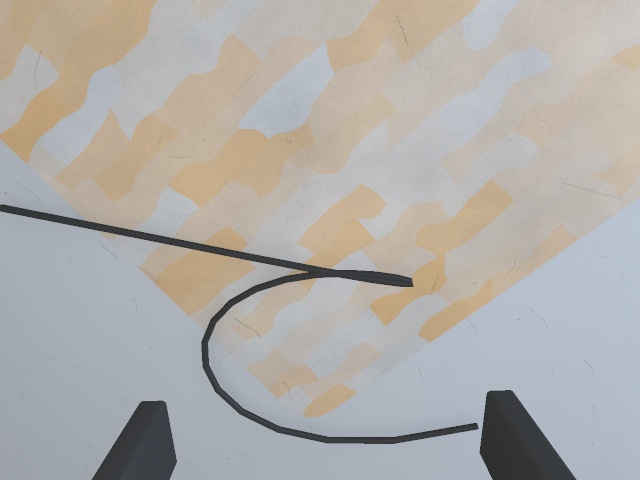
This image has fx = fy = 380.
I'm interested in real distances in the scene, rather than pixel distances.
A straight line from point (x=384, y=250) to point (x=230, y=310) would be 81 mm long.
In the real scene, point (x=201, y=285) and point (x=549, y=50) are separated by 183 mm, point to point.
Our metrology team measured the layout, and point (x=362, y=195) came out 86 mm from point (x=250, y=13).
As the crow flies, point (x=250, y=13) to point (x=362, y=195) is 86 mm.
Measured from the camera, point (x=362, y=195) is 171 mm away.
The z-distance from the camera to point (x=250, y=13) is 149 mm.
